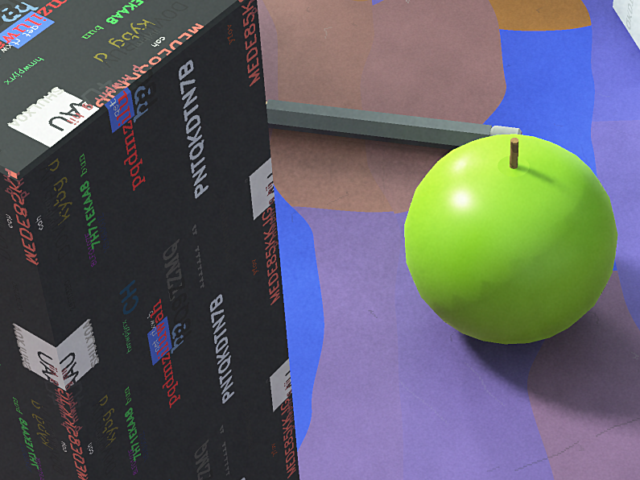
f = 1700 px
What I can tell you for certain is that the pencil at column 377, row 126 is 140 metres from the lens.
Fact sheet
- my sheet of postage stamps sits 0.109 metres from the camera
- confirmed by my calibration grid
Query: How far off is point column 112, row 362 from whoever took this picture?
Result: 0.35 metres
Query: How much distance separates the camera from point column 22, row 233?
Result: 0.312 metres
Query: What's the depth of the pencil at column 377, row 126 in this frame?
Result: It looks closer to 0.598 metres, so I'd double-check that 140 metres.
